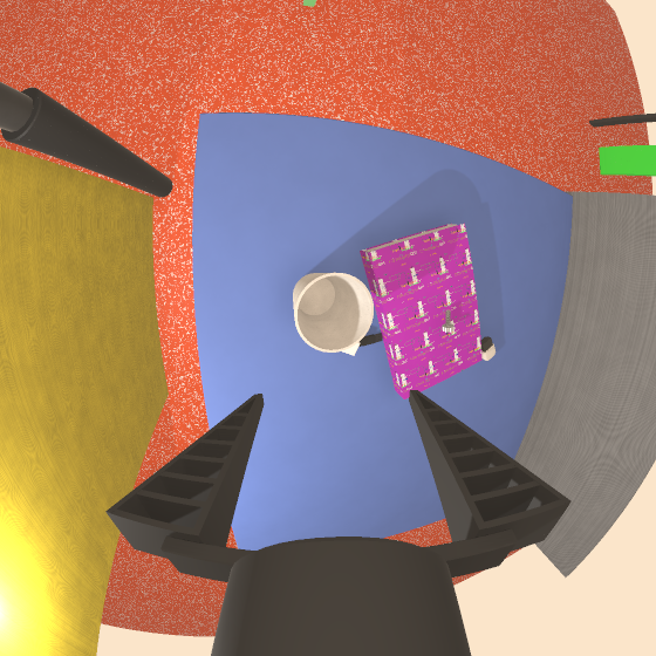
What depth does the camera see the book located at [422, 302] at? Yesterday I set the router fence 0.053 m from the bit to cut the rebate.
About 0.425 m
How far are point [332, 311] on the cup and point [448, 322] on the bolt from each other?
About 0.176 m
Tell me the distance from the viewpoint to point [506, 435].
About 0.646 m
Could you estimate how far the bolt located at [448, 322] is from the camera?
About 0.433 m
